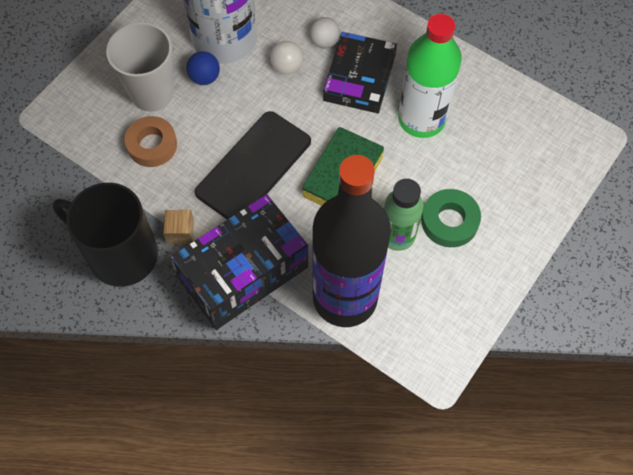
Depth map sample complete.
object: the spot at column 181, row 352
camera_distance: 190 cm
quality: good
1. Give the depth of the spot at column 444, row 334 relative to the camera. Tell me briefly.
113.3 cm from the camera.
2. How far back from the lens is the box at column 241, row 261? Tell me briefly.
109.3 cm from the camera.
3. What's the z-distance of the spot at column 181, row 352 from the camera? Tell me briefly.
It's 190 cm away.
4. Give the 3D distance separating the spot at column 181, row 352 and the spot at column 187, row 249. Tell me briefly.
It comes to 84.4 cm.
